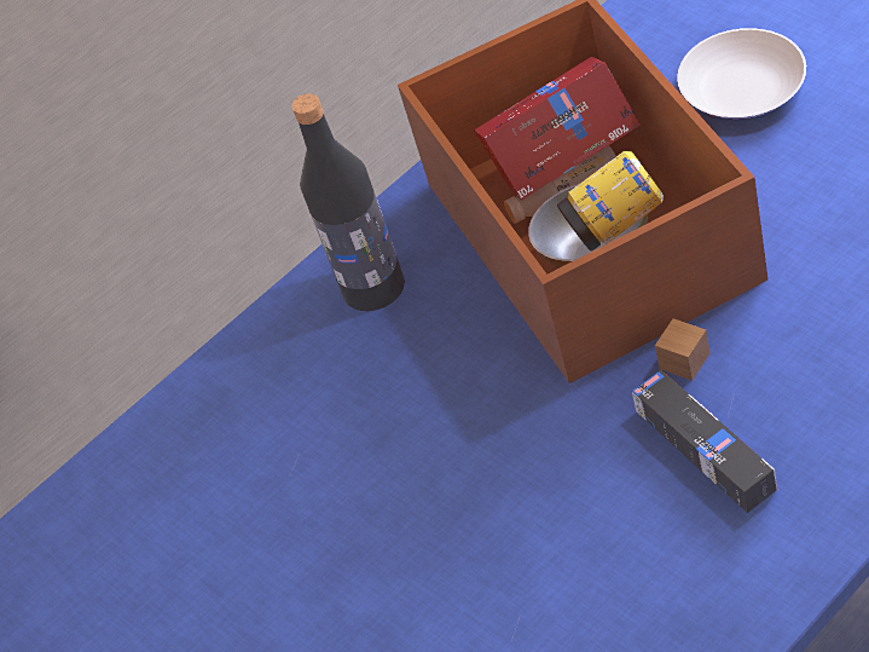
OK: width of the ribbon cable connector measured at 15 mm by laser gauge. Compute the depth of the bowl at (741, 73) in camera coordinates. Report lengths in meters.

2.39 m.

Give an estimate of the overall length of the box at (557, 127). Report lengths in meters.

0.17 m.

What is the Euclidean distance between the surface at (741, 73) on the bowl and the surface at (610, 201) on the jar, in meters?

0.4 m.

